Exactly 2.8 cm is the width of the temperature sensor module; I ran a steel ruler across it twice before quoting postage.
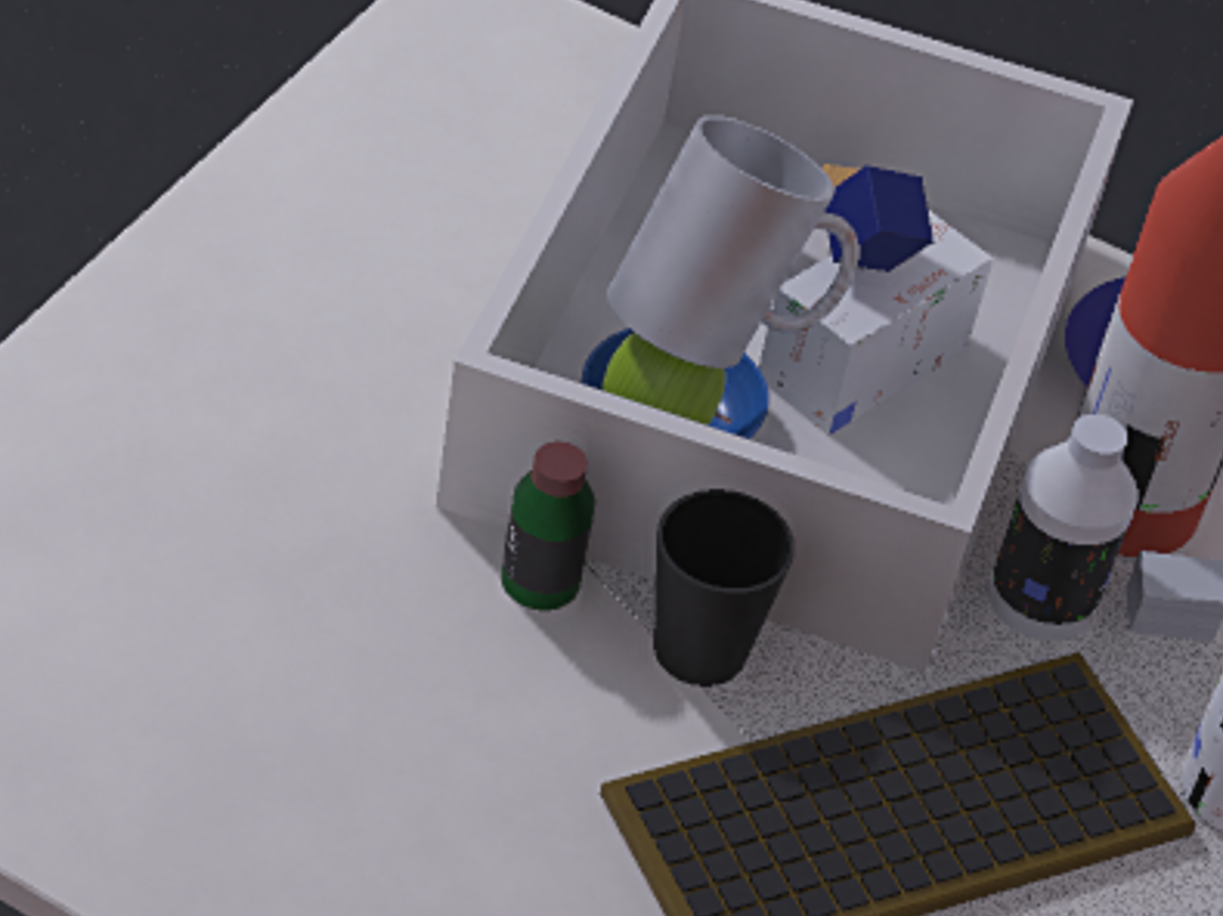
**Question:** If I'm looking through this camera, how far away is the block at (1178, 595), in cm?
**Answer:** Roughly 182 cm.

